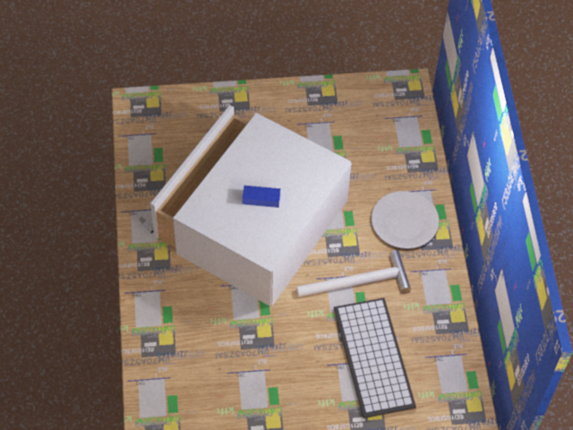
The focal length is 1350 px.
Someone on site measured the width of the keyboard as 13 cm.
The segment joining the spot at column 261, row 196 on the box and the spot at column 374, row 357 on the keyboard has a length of 48 cm.
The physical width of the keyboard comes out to 13 cm.
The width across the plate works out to 17 cm.
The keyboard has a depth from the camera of 328 cm.
